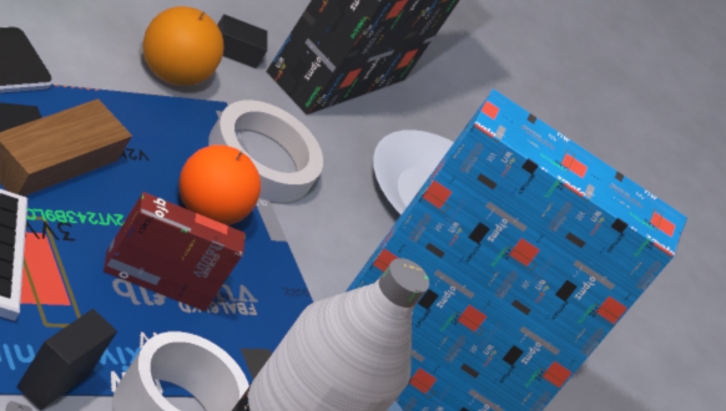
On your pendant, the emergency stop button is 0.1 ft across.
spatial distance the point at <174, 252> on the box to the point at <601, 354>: 1.6 ft
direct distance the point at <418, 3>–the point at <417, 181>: 0.6 ft
